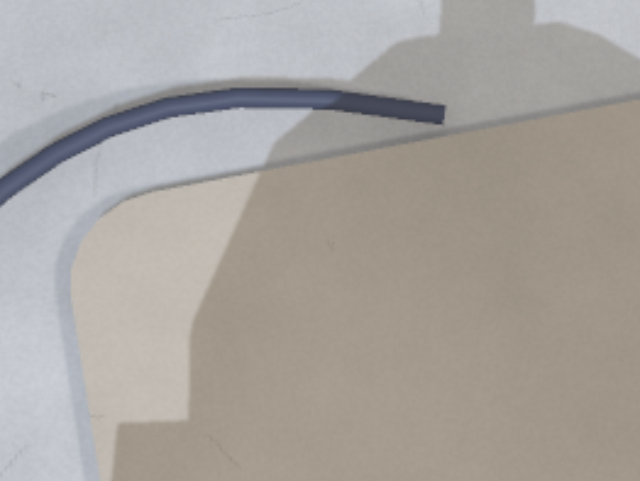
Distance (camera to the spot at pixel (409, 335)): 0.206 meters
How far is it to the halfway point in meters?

0.103

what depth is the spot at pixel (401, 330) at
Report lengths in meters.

0.206

